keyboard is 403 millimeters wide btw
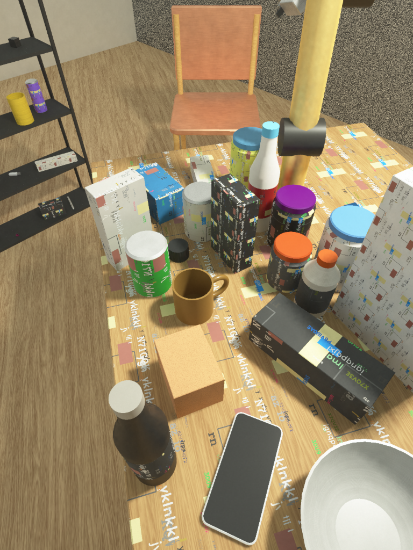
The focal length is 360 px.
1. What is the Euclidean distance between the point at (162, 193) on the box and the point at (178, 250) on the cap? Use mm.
about 144 millimeters
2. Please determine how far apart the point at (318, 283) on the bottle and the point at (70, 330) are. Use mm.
about 1227 millimeters
